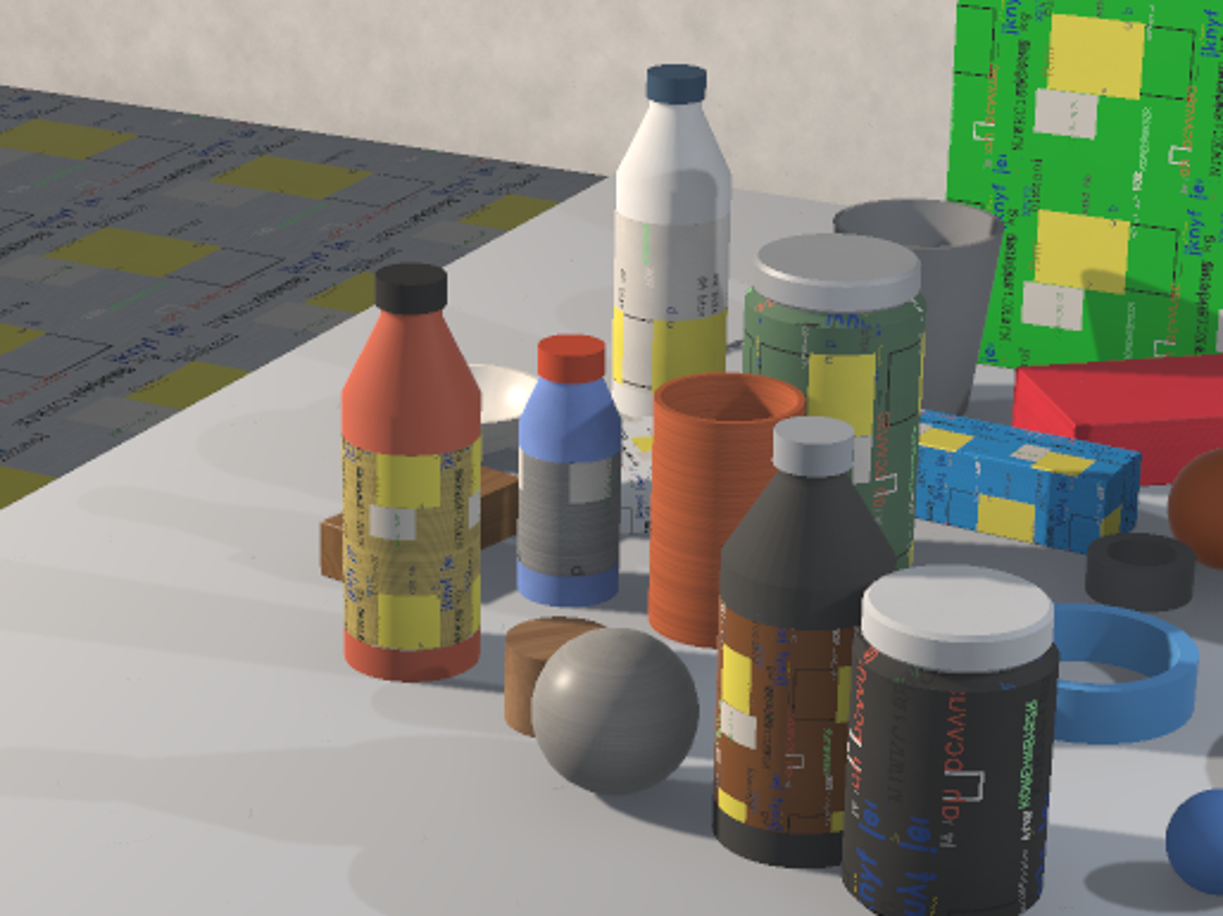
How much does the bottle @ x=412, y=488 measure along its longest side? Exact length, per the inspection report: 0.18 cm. That 0.18 cm doesn't fit this picture. I'd estimate 0.18 m.
